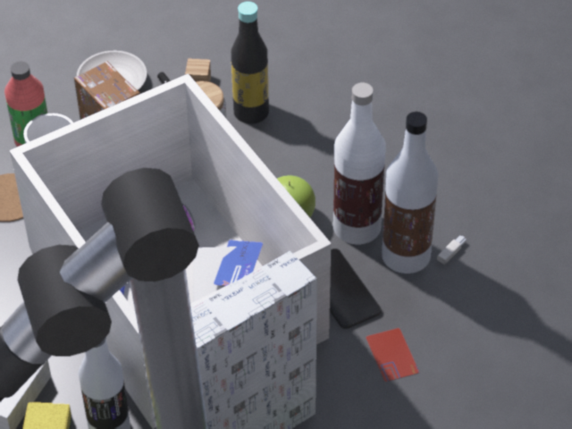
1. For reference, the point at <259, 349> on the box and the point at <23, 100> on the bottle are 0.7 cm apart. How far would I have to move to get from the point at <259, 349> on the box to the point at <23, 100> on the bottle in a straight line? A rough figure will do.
That 0.7 cm doesn't fit this picture. I'd estimate 0.7 m.
